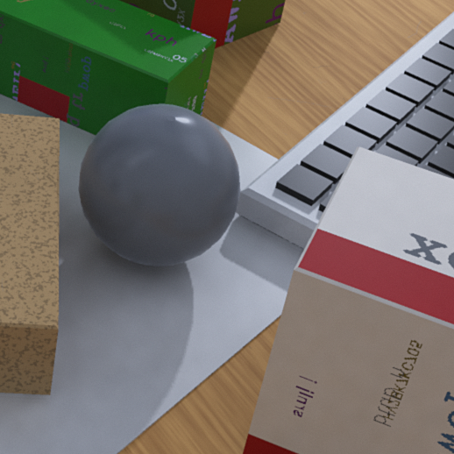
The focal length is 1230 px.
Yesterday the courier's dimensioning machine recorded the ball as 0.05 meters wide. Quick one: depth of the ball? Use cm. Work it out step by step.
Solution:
Real size ~ 5.0 cm (given)
Endpoints: (79, 185), (239, 185)
Apparent size = 239 - 79 = 160 px
Depth = focal length * real size / apparent size = 1230 * 5.0 / 160 = 38.4 cm
